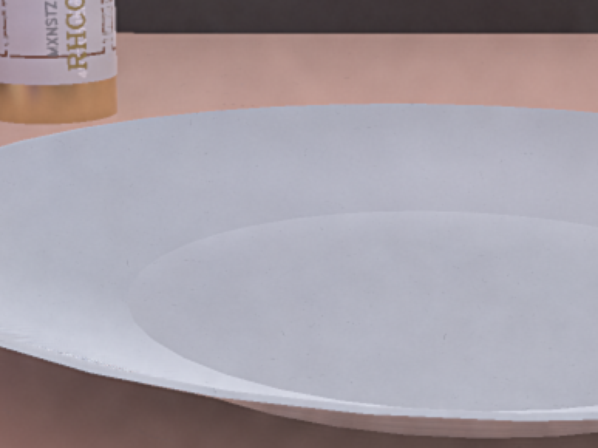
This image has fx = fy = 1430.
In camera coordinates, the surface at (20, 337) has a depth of 0.247m.
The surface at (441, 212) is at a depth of 0.403m.
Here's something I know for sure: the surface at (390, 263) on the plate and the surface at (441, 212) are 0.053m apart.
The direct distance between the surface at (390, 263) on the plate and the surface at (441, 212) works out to 0.053m.
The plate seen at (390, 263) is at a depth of 0.346m.
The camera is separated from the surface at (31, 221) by 0.344m.
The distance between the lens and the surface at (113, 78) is 0.551m.
